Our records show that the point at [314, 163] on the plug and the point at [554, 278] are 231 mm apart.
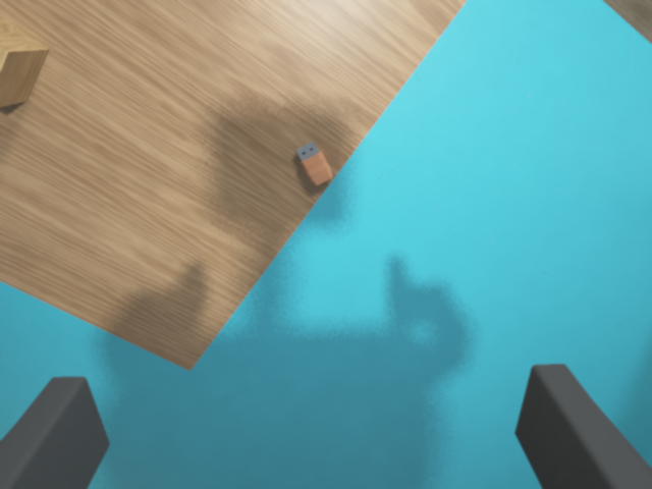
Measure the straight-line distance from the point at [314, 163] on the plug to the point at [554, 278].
231 mm.
